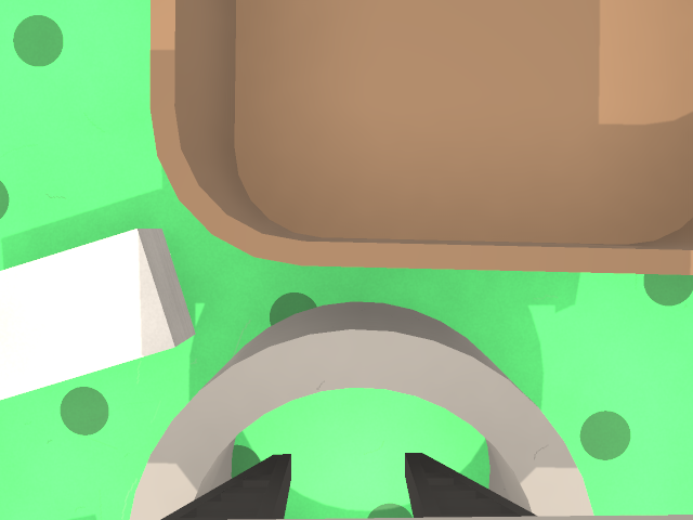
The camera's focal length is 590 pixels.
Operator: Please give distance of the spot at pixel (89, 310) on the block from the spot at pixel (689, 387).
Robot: 16.8 cm
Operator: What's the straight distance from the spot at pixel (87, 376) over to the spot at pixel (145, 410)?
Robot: 2 cm
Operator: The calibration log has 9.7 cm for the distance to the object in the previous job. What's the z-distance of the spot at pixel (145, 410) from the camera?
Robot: 17.4 cm
